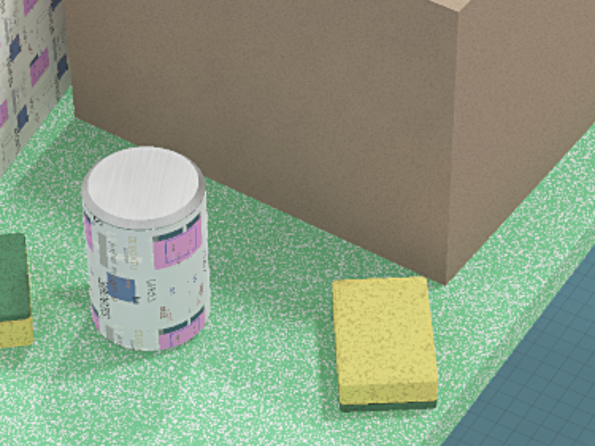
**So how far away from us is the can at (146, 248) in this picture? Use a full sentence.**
In camera coordinates, the can at (146, 248) has a depth of 1.4 m.

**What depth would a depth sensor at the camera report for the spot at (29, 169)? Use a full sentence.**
The depth at the spot at (29, 169) is 1.6 m.

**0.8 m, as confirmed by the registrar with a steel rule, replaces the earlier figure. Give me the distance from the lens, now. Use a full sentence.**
The camera is separated from the spot at (29, 169) by 0.8 m.

